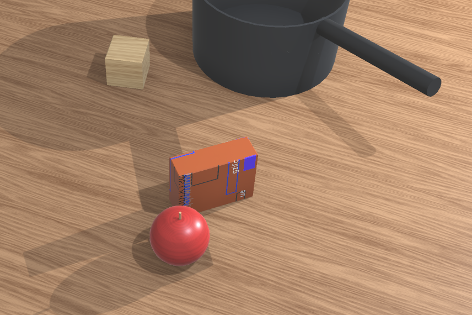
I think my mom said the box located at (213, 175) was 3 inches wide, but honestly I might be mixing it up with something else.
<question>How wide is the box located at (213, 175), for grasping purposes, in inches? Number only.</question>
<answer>3.8</answer>
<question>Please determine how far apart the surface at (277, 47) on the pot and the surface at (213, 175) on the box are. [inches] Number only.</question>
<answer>7.7</answer>
